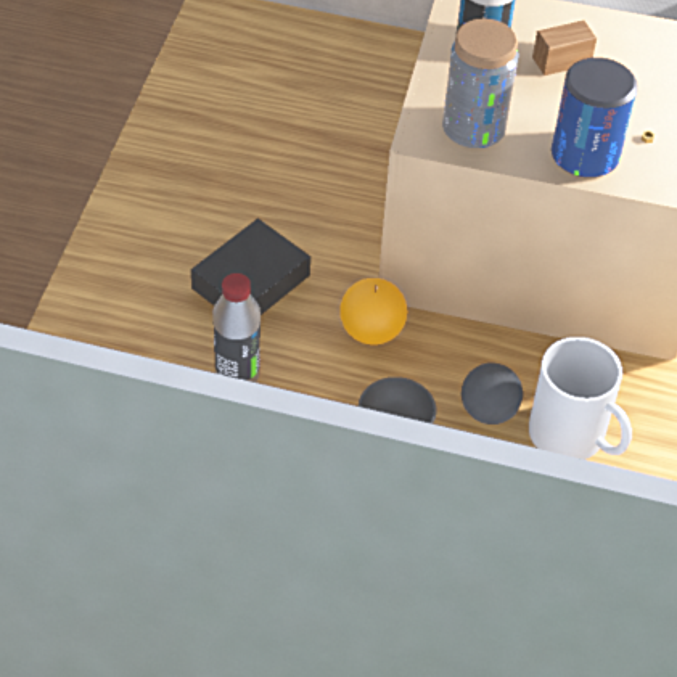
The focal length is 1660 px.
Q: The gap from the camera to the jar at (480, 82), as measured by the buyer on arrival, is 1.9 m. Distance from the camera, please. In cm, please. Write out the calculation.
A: Depth = 190.0 cm (as stated)
No estimate is needed, so the answer is 190.0 cm.
